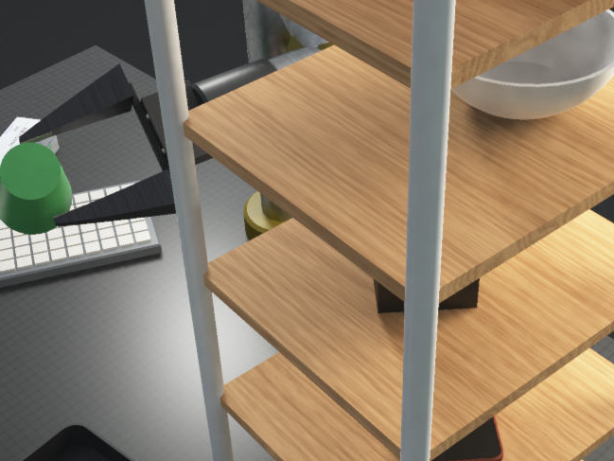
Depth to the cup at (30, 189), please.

88.1 cm

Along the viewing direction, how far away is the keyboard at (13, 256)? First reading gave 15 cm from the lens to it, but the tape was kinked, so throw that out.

119.9 cm

